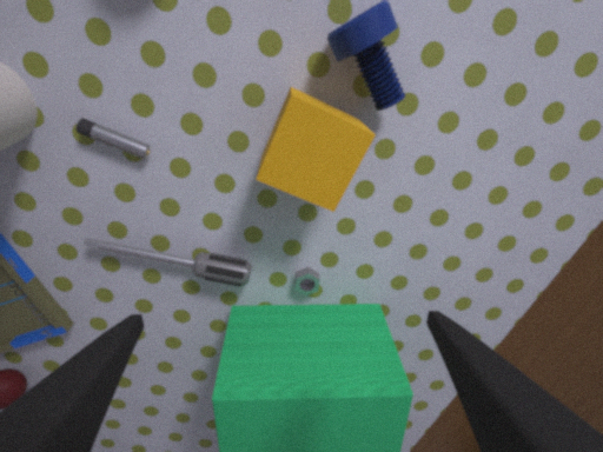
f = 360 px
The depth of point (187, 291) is 30.1 centimeters.
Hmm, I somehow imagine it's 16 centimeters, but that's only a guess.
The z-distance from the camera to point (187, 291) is 30.1 centimeters.
